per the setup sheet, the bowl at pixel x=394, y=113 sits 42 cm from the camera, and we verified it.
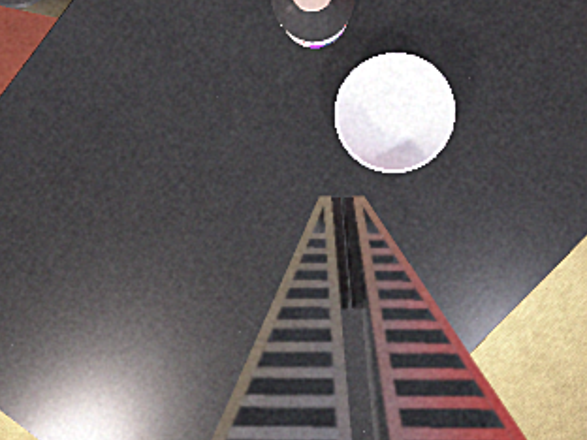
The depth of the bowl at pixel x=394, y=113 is 42 cm.
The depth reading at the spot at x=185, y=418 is 50 cm.
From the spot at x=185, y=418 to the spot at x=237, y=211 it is 19 cm.
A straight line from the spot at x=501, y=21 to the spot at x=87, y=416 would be 47 cm long.
